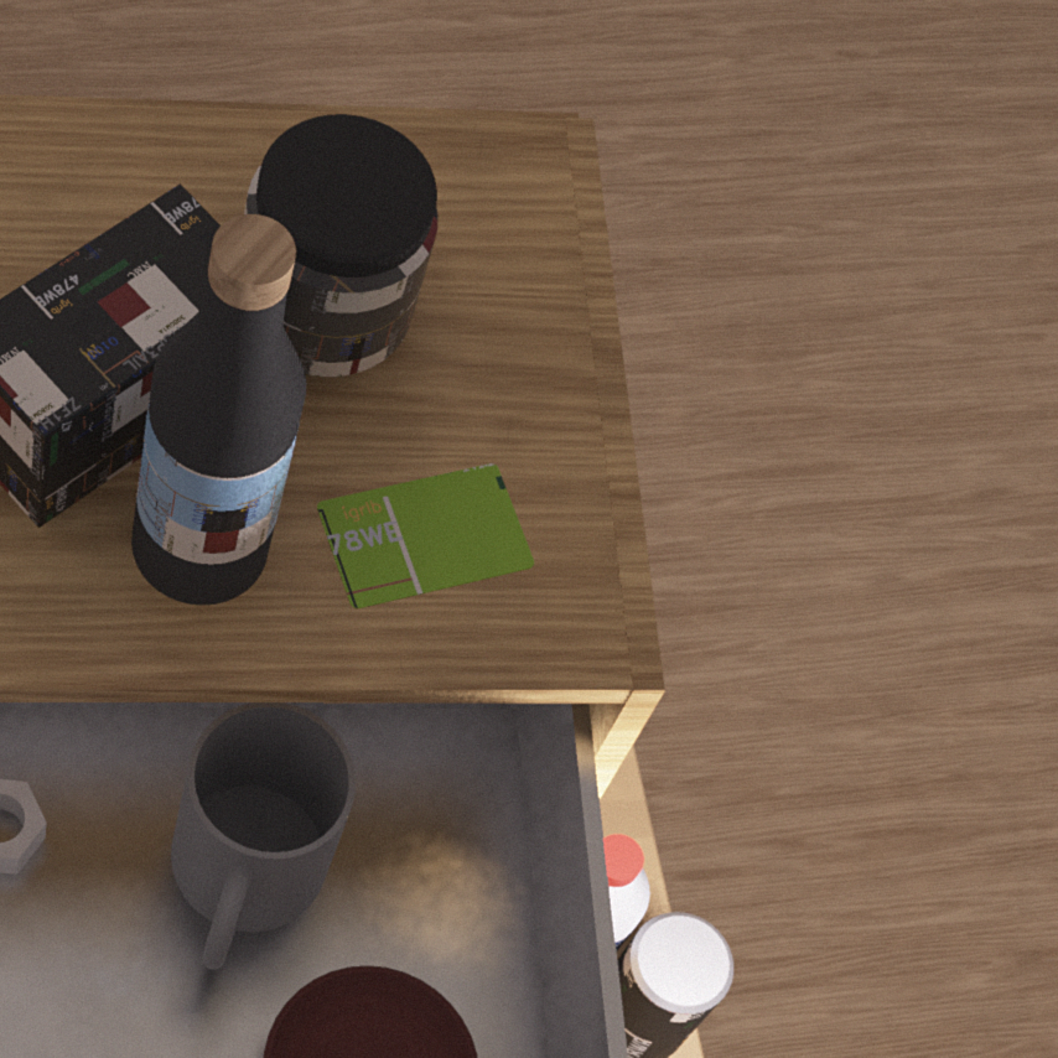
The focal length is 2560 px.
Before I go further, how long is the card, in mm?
approx. 85 millimetres
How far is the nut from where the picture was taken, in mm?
approx. 1197 millimetres
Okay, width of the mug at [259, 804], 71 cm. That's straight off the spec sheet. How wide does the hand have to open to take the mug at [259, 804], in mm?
I think there's been a mix-up: it looks like 71 millimetres, not 71 cm.
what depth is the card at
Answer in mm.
approx. 1129 millimetres
